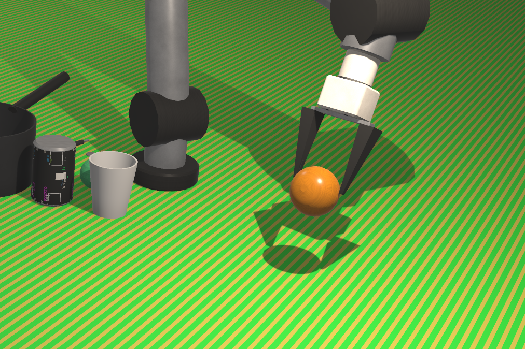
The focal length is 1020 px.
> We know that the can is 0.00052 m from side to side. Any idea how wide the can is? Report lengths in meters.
That 0.00052 m doesn't fit this picture. I'd estimate 0.07 m.
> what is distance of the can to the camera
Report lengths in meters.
1.76 m
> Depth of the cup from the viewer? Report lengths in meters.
1.74 m
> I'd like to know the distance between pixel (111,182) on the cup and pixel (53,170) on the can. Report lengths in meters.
0.11 m
